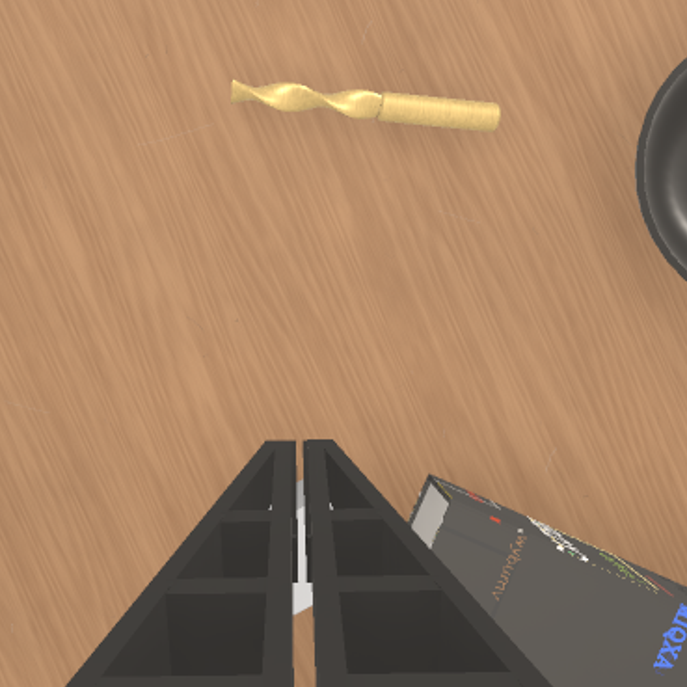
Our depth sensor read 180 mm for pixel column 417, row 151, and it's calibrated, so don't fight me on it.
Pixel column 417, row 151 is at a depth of 180 mm.
